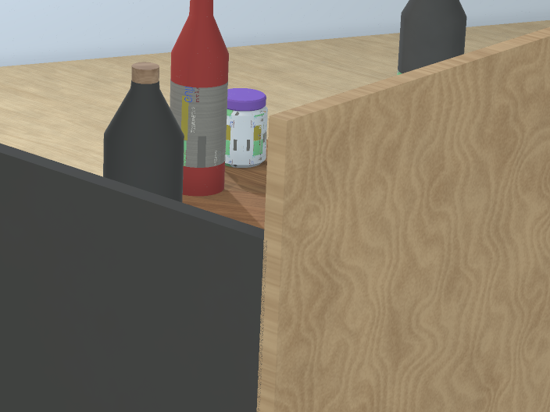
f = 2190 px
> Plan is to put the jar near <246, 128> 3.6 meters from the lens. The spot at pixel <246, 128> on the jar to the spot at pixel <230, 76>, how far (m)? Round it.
Looks like 2.7 meters.
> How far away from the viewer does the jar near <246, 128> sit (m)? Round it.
3 meters.
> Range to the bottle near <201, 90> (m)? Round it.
2.9 meters from the camera.
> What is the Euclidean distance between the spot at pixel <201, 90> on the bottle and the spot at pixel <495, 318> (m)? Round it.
Looks like 0.7 meters.
